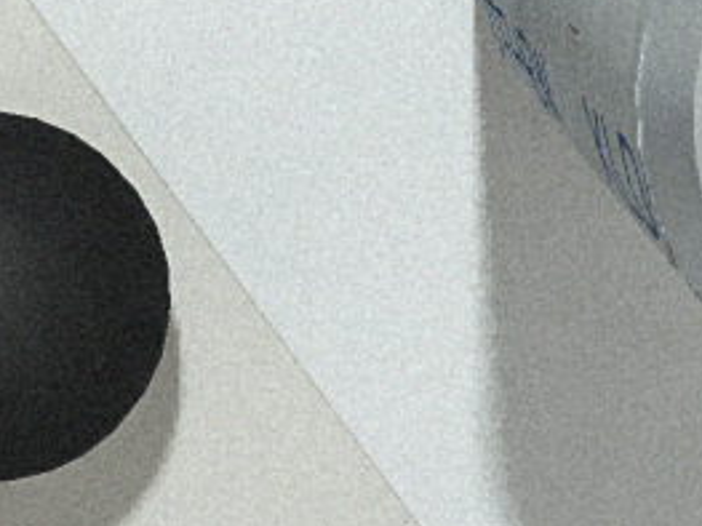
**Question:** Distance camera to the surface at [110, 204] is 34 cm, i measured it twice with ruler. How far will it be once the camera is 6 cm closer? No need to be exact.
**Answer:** 28 cm.

